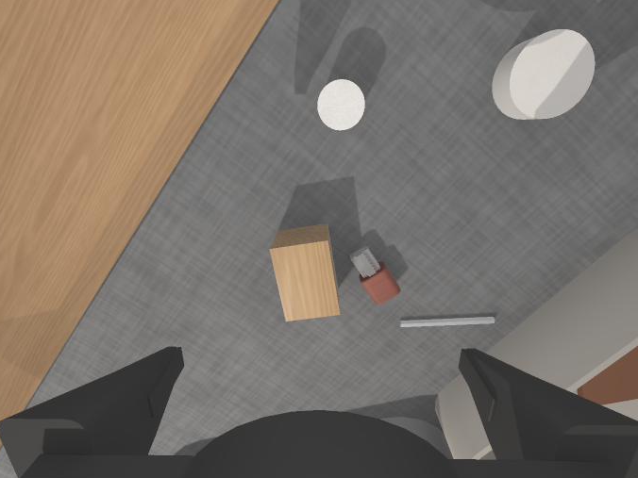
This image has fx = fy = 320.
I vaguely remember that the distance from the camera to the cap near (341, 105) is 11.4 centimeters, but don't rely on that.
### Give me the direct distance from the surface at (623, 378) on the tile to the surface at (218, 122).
~30 centimeters.

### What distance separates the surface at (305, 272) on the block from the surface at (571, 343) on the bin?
~15 centimeters.

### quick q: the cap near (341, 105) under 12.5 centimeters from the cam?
No.

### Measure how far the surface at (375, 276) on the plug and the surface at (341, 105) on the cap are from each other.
~9.5 centimeters.

